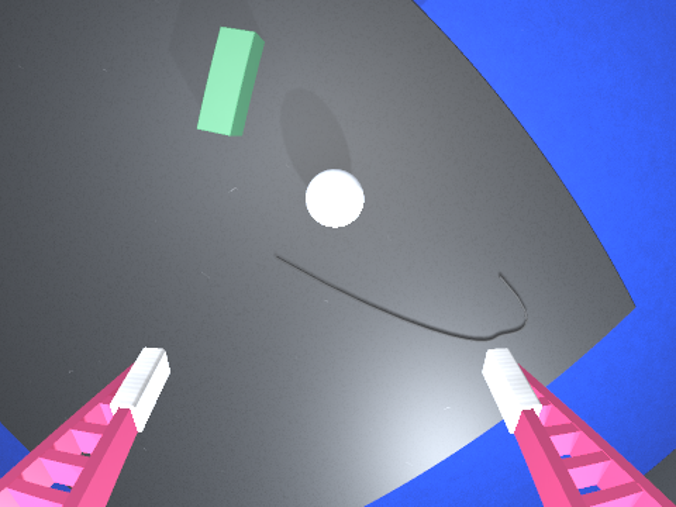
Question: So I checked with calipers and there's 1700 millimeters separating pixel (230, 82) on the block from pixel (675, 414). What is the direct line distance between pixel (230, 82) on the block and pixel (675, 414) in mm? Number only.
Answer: 1700

